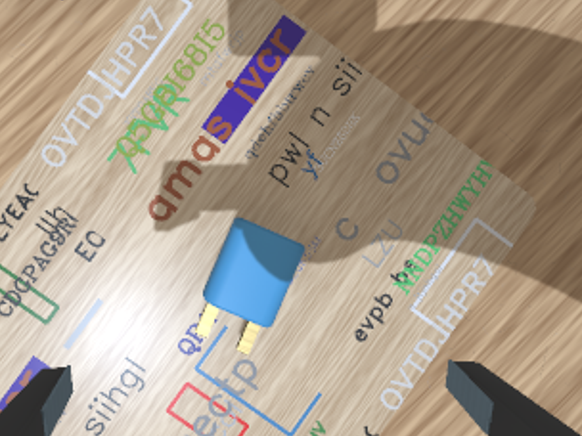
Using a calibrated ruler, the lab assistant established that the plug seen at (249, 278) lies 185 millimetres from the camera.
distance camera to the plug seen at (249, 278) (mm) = 185
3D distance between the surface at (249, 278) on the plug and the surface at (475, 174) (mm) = 137
